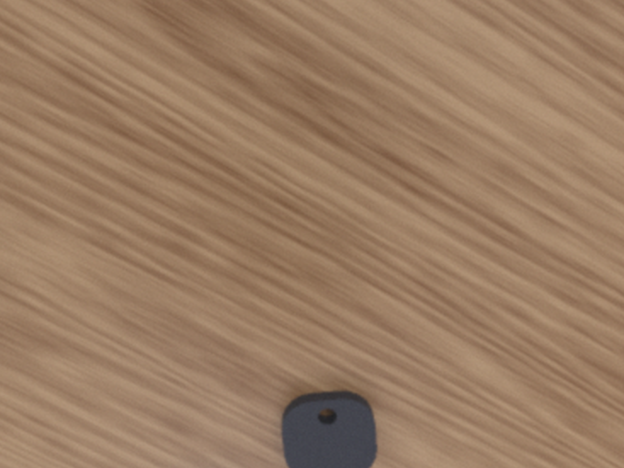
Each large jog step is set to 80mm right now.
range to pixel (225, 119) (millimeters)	160
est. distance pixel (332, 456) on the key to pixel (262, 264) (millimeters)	46
